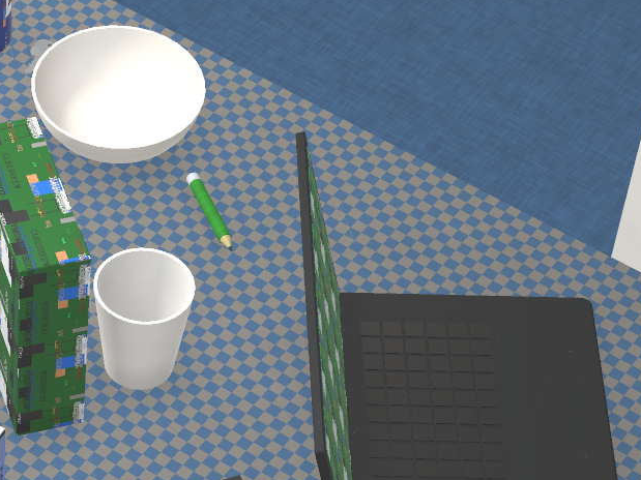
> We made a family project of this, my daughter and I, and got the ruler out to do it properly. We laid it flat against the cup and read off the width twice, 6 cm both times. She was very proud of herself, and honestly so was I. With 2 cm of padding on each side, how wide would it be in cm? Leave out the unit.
10
